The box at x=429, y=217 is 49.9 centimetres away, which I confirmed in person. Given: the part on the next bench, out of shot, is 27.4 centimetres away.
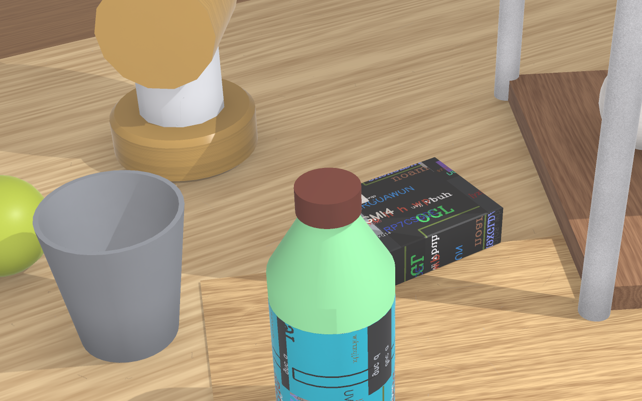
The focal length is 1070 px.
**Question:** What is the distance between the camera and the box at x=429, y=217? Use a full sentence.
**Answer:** Measured from the camera, the box at x=429, y=217 is 49.9 centimetres away.

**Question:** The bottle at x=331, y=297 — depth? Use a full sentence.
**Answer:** Seen from the camera, the bottle at x=331, y=297 lies at a depth of 35.7 centimetres.

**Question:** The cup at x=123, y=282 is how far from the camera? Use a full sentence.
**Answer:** Measured from the camera, the cup at x=123, y=282 is 42.5 centimetres away.

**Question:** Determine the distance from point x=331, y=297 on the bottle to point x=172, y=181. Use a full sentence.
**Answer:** Measured in 3D, the distance from point x=331, y=297 on the bottle to point x=172, y=181 is 23.4 centimetres.

